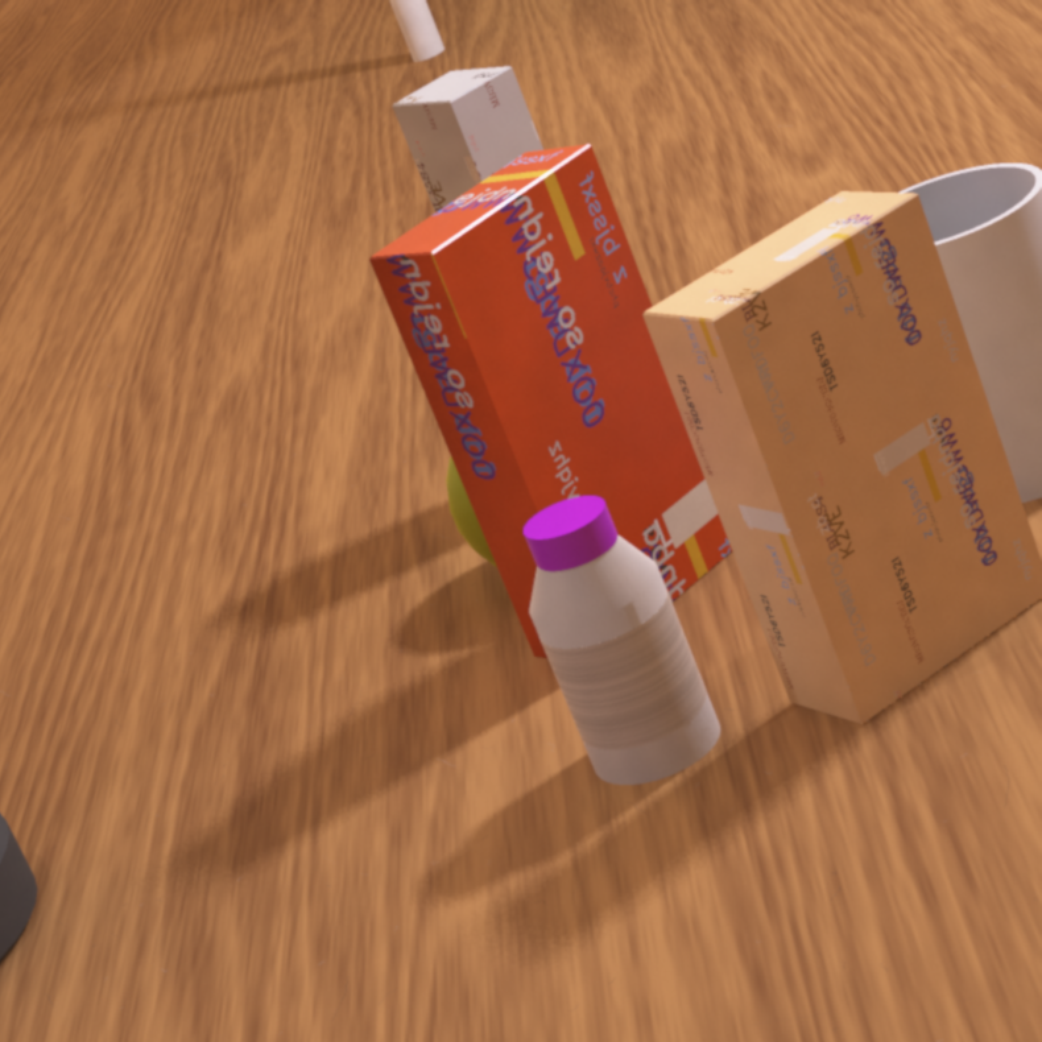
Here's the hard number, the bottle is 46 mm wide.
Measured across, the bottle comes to 46 mm.
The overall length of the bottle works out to 102 mm.
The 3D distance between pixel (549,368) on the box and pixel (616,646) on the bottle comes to 140 mm.
